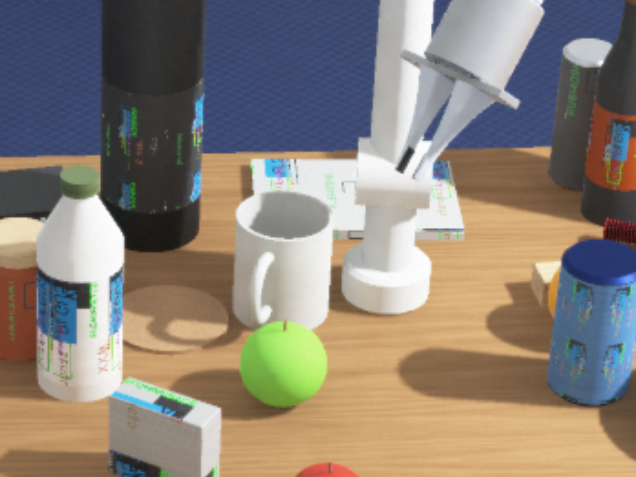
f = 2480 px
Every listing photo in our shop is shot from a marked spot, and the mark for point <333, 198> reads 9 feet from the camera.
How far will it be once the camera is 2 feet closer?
7 feet.
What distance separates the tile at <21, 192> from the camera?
9 feet.
